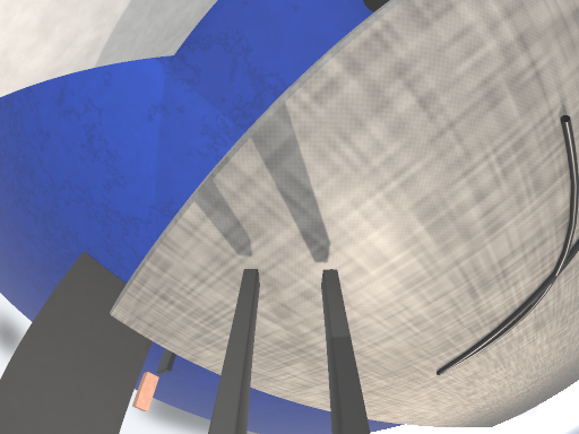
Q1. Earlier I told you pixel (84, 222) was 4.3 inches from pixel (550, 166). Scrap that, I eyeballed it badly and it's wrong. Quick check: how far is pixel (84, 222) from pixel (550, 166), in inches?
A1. In the real scene, pixel (84, 222) and pixel (550, 166) are separated by 61.2 inches, point to point.

